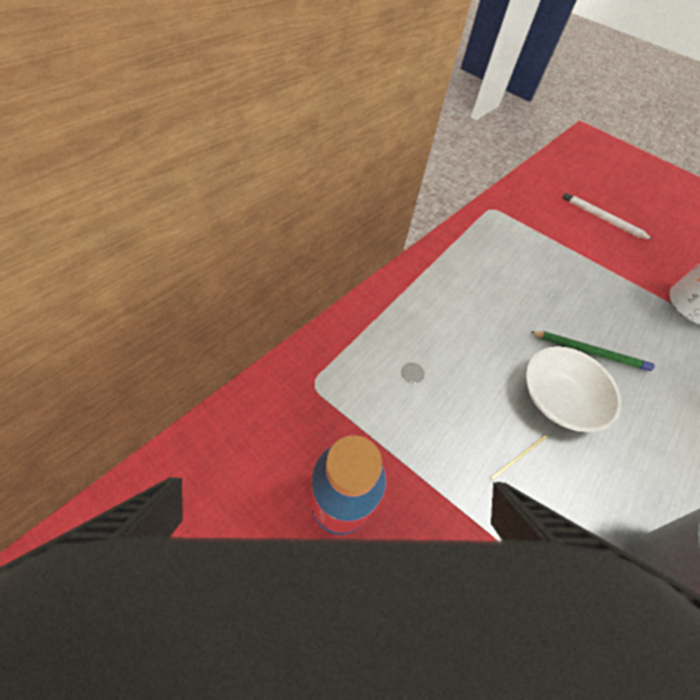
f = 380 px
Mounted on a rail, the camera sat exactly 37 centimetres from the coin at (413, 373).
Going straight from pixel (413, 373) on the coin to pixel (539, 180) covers 40 centimetres.
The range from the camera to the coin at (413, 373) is 37 centimetres.
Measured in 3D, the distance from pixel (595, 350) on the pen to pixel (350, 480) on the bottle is 33 centimetres.
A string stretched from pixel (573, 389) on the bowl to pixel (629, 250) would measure 26 centimetres.
